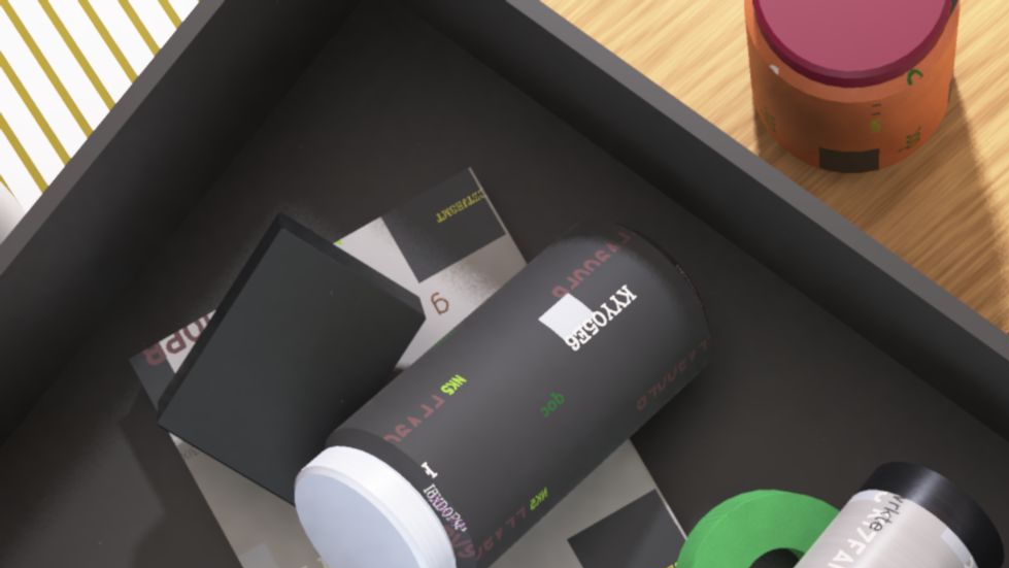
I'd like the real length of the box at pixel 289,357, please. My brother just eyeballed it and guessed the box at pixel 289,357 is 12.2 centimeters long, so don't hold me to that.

8.7 centimeters

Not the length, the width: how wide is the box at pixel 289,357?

6.1 centimeters

